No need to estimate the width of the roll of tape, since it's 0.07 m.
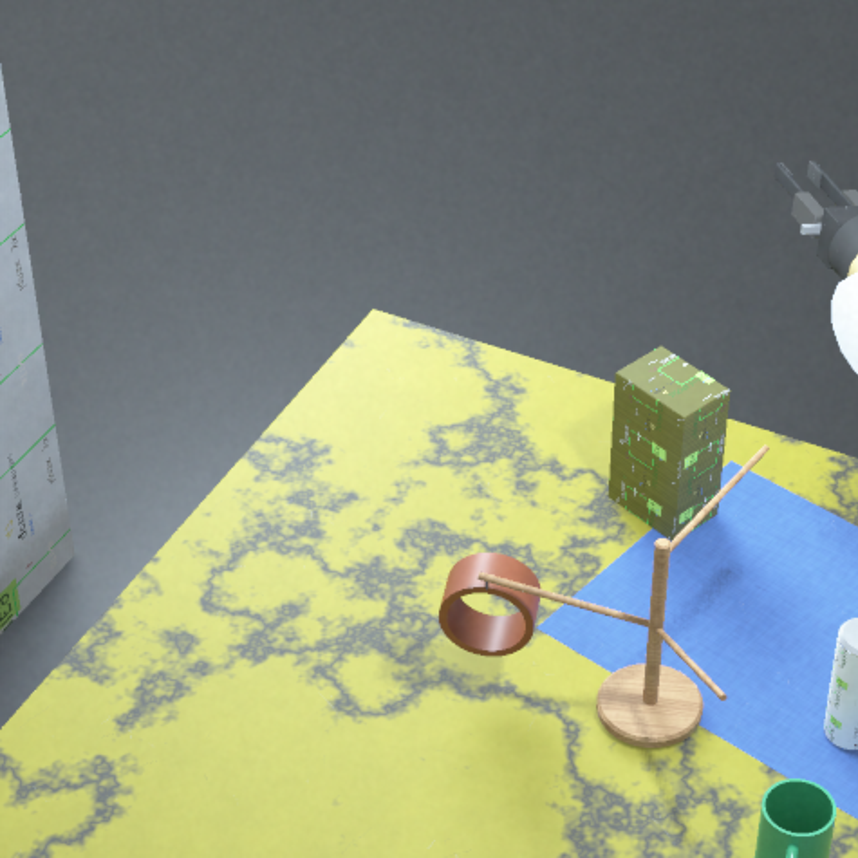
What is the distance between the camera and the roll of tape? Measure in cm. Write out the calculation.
Actual size ≈ 7.0 cm (as stated)
Opposite edges: (445, 593), (535, 616)
Size in the image = √((535 − 445)² + (616 − 593)²) = 93 px
Focal length ≈ 2220 px
Distance from the camera = focal length × actual size / size in the image = 2220 × 7.0 / 93 = 167.1 cm
